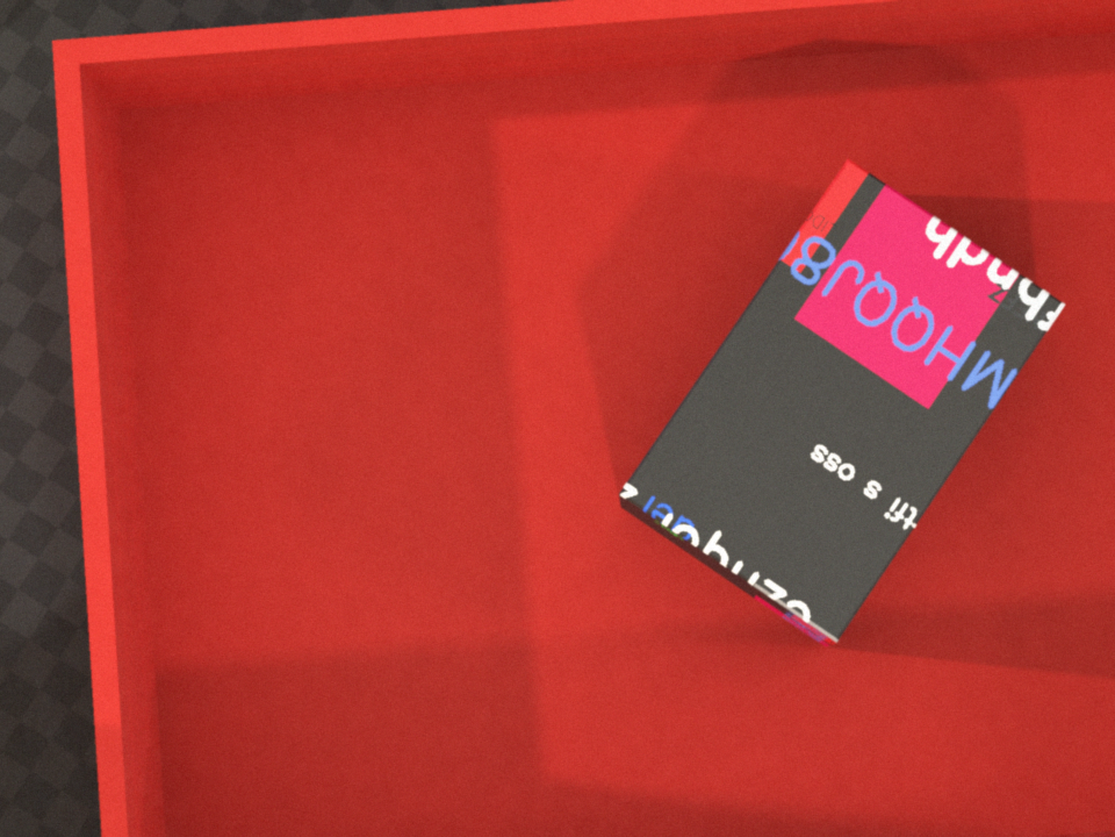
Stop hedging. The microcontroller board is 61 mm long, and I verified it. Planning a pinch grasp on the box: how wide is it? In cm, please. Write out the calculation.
Distance from the camera ≈ 94.8 cm
Endpoints: (731, 330), (947, 477)
Size in the image = √((947 - 731)² + (477 - 330)²) = 261 px
Focal length ≈ 3280 px
True size = distance from the camera · size in the image / focal length = 94.8 · 261 / 3280 = 7.5 cm
